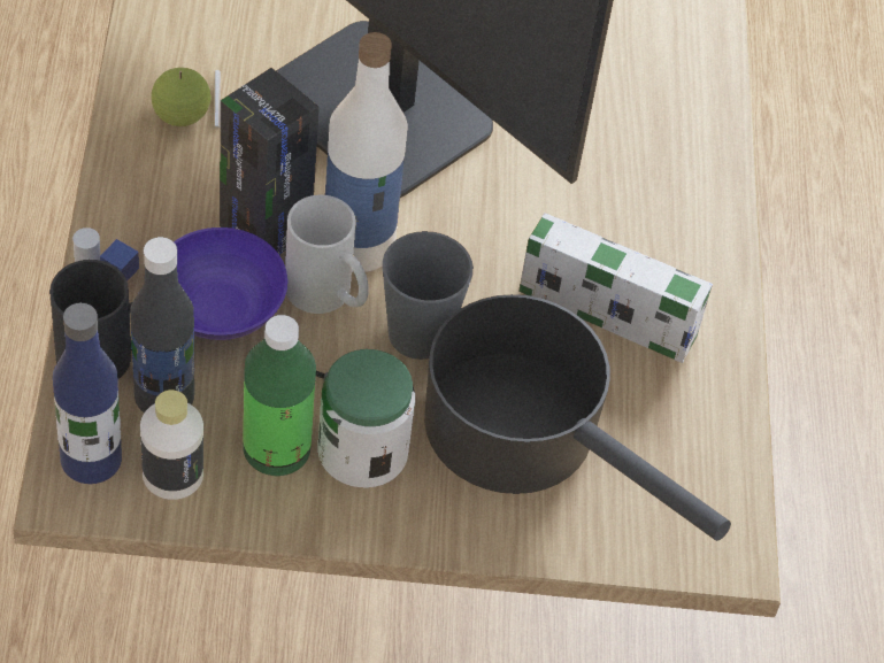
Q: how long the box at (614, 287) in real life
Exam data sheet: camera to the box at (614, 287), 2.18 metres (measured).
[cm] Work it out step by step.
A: Distance from the camera = 218.0 cm (from the question)
Edges: (525, 250), (700, 324)
Size in pixels = √((700 - 525)² + (324 - 250)²) = 190 px
Focal length ≈ 2220 px
True size = distance from the camera × size in pixels / focal length = 218.0 × 190 / 2220 = 18.7 cm
